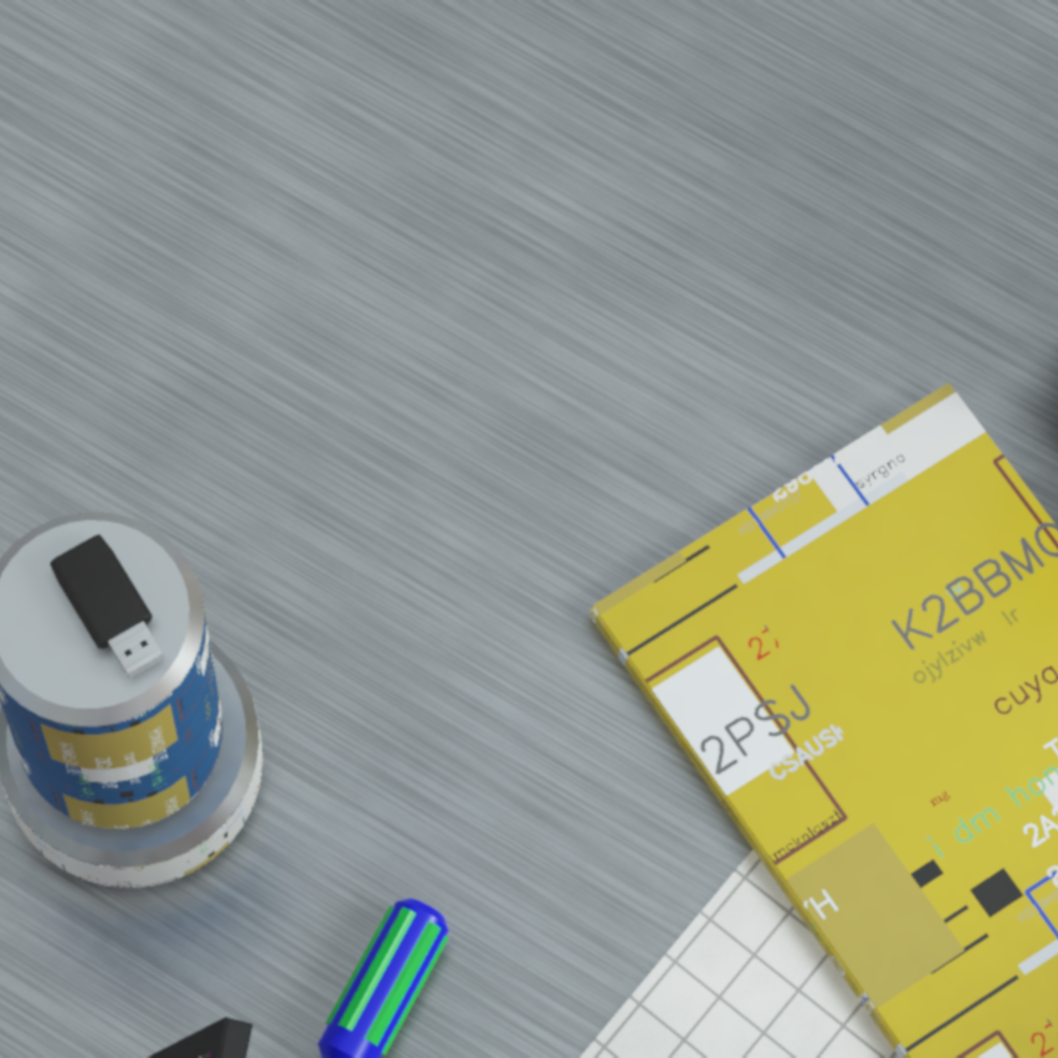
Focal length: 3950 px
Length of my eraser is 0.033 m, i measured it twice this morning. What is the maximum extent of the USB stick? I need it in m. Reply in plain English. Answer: The overall length of the USB stick works out to 0.042 m.
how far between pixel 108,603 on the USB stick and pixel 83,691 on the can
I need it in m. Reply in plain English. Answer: Measured point to point, pixel 108,603 on the USB stick and pixel 83,691 on the can are 0.027 m apart.
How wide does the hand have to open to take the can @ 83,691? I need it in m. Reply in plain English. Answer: The span of the can @ 83,691 from edge to edge is 0.063 m.
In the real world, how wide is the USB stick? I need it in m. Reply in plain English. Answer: The width across the USB stick works out to 0.018 m.
